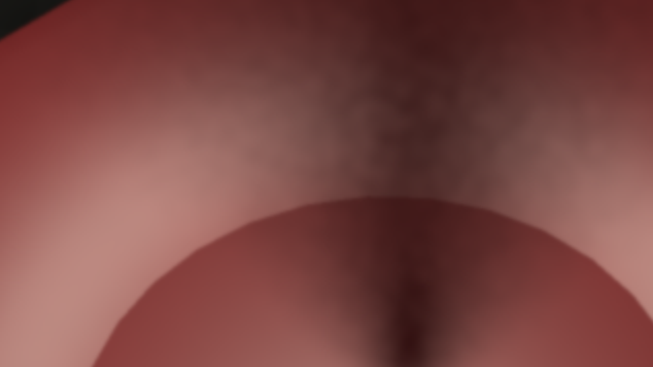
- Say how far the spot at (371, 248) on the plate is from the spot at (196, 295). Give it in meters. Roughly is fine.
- About 0.03 m.
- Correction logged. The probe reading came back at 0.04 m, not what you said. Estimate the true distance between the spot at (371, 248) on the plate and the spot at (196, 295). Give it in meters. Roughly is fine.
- 0.04 m.
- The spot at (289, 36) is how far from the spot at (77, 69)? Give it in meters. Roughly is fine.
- About 0.04 m.
